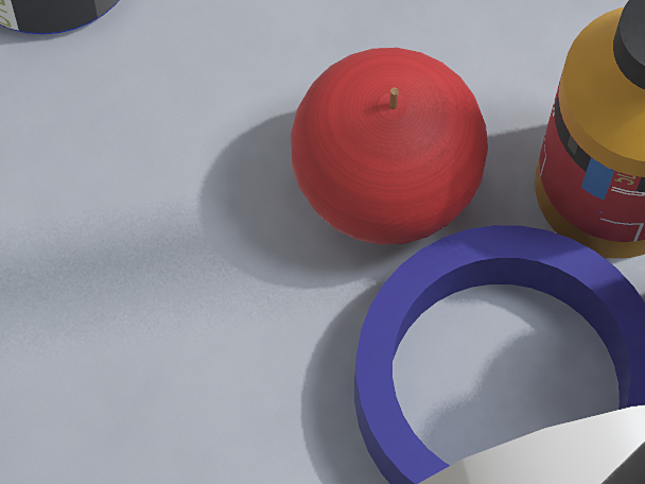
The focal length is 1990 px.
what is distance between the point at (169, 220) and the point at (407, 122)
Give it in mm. Looks like 99 millimetres.
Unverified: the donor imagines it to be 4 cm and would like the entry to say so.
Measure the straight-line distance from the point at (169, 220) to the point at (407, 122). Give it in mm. Close to 99 millimetres.
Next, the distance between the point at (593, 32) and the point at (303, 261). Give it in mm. Approximately 130 millimetres.
